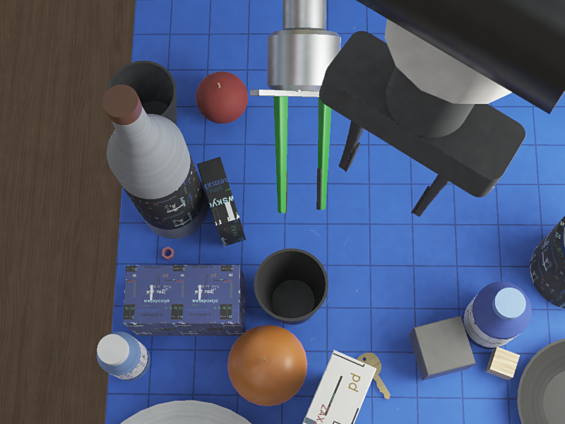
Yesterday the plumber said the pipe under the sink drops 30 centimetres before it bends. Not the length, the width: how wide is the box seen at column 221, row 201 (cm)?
2.5 centimetres

